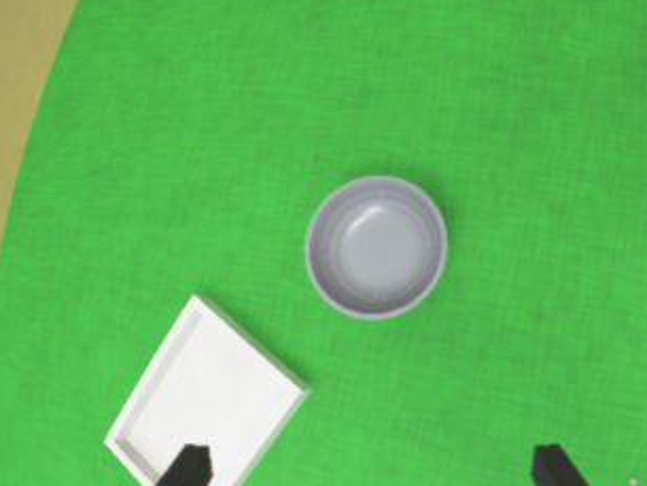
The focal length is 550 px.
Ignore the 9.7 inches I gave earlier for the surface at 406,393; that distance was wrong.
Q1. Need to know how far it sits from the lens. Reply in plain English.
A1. The range from the camera to the surface at 406,393 is 12.9 inches.

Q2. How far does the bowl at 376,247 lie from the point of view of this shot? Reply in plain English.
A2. Seen from the camera, the bowl at 376,247 lies at a depth of 13.7 inches.

